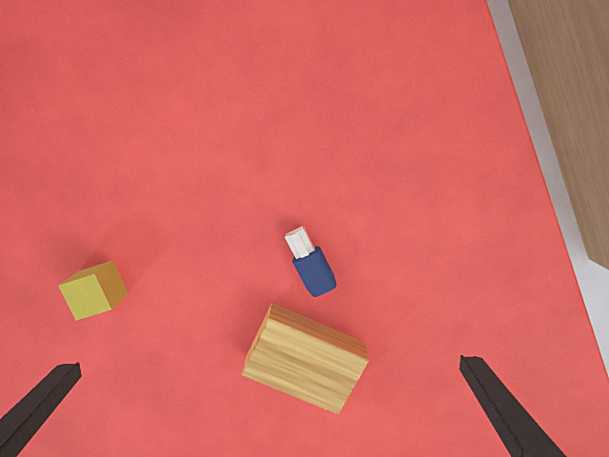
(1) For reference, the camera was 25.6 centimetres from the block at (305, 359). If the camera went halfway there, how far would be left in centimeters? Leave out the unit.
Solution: 12.8
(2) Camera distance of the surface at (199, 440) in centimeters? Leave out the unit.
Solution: 29.9
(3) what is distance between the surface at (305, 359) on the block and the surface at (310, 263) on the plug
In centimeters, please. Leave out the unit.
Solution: 5.7
